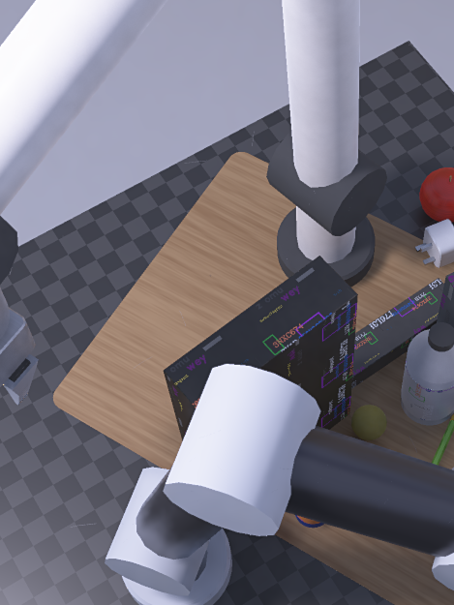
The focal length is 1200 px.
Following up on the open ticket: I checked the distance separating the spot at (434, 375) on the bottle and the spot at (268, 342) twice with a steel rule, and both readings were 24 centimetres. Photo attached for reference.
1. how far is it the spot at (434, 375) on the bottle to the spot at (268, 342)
24 centimetres
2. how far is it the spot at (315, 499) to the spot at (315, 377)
33 centimetres
